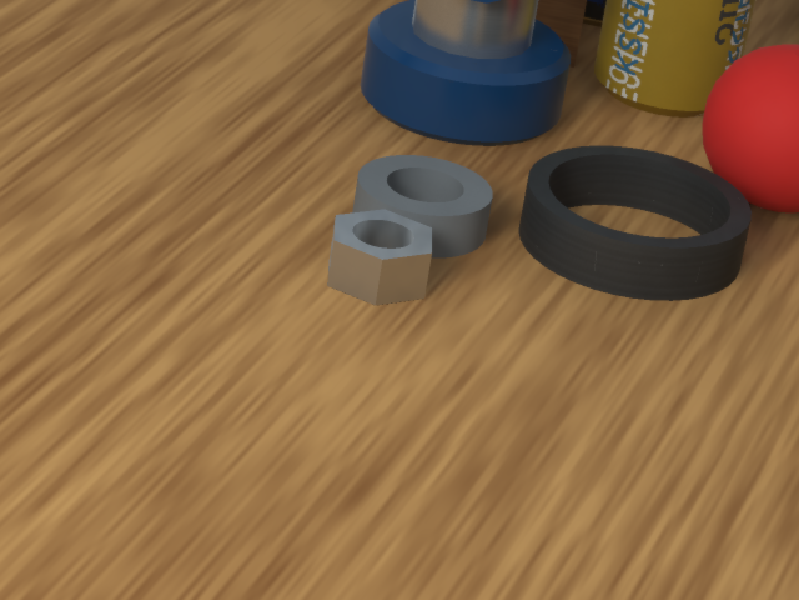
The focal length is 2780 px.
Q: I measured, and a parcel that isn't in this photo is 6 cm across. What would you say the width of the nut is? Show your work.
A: Distance from the camera ≈ 107.9 cm
Edges: (331, 250), (430, 264)
Size in the image = √((430 − 331)² + (264 − 250)²) = 100 px
Physical size = distance from the camera × size in the image / focal length = 107.9 × 100 / 2780 = 3.9 cm
